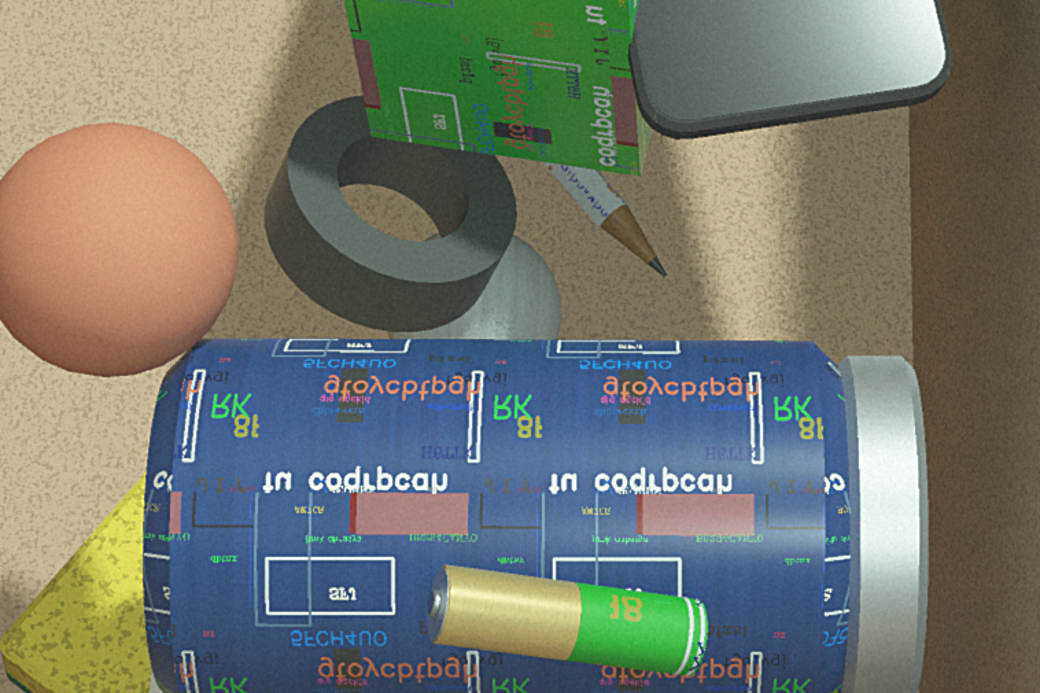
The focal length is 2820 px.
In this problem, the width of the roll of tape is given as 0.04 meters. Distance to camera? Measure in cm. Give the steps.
Actual size ≈ 4.0 cm (given)
Edges: (278, 174), (494, 271)
Size in pixels = √((494 − 278)² + (271 − 174)²) = 237 px
Distance from the camera = focal length × actual size / size in pixels = 2820 × 4.0 / 237 = 47.6 cm
